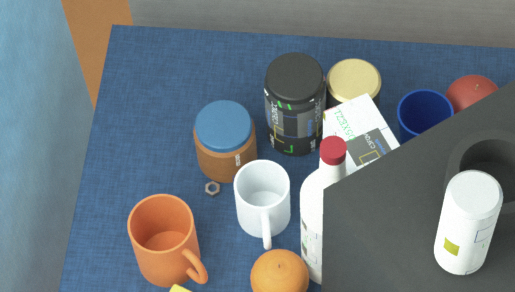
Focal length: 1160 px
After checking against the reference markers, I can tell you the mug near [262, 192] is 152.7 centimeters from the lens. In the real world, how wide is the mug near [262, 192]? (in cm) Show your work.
Distance ≈ 152.7 cm (as stated)
Opposite edges: (236, 205), (289, 204)
Span in the image = √((289 - 236)² + (205 - 204)²) = 53 px
Actual span = distance × span in the image / focal length = 152.7 × 53 / 1160 = 7.0 cm
